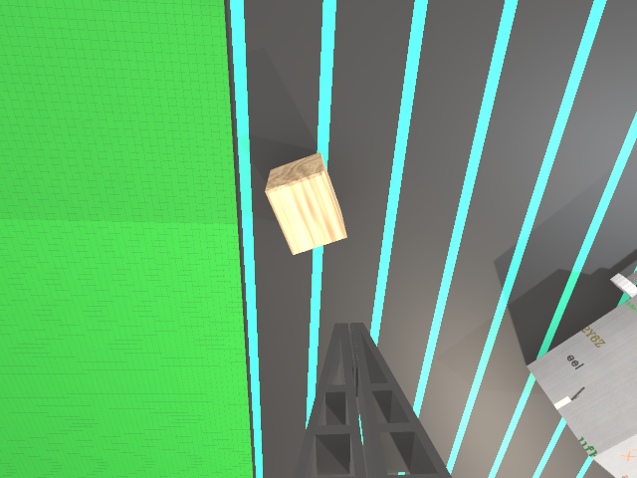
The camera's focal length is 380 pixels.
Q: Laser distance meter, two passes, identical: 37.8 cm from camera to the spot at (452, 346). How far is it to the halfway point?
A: 18.9 cm.
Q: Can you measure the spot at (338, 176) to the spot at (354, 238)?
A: 5.6 cm.
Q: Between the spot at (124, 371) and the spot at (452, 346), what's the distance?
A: 148.3 cm.
